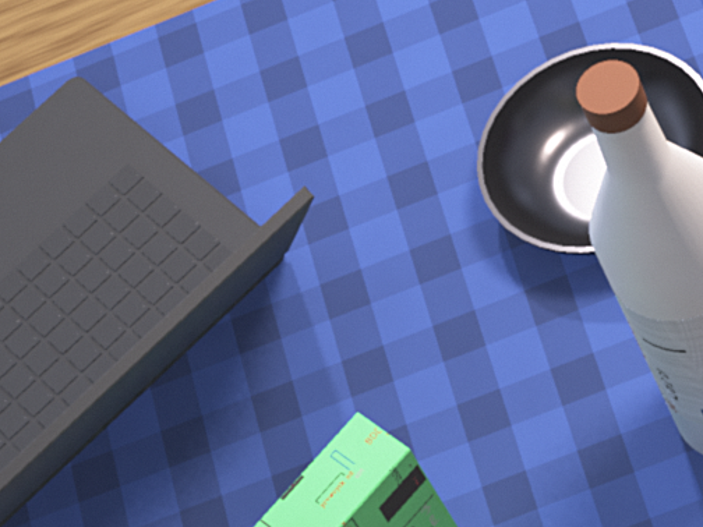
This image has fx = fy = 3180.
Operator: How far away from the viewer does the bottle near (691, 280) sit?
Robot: 5.1 ft
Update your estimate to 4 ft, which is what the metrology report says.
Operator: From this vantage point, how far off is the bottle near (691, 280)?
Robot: 4 ft
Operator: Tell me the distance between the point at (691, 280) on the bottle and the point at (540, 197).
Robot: 0.7 ft
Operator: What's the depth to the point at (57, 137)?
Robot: 5 ft
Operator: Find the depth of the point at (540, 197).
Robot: 4.7 ft
